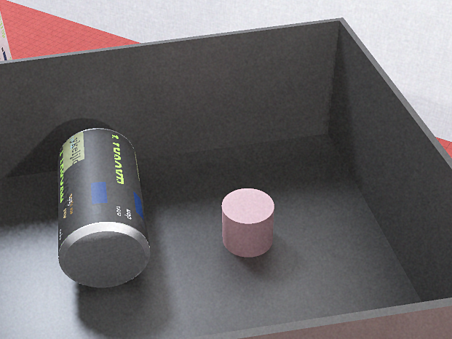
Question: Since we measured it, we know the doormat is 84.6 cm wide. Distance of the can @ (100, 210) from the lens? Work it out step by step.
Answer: Physical span ≈ 6.3 cm
Edges: (58, 208), (143, 208)
Span in pixels = 143 - 58 = 85 px
Focal length ≈ 650 px
Depth = focal length · physical span / span in pixels = 650 · 6.3 / 85 = 48.2 cm
